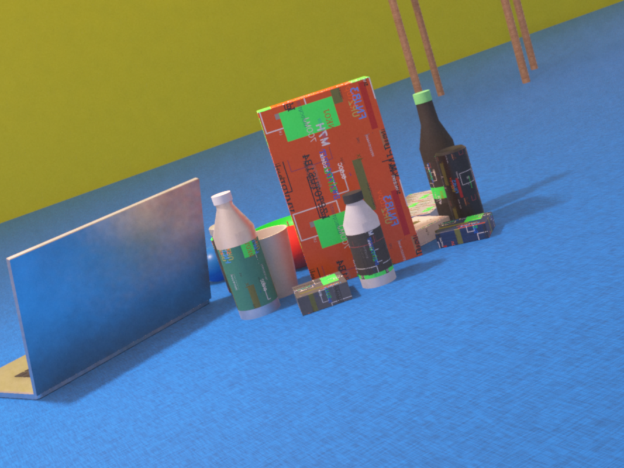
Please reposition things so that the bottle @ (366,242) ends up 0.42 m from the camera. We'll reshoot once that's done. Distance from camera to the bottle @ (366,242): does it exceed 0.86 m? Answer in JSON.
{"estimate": true}
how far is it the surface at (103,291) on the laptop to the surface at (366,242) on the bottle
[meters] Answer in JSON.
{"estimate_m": 0.4}
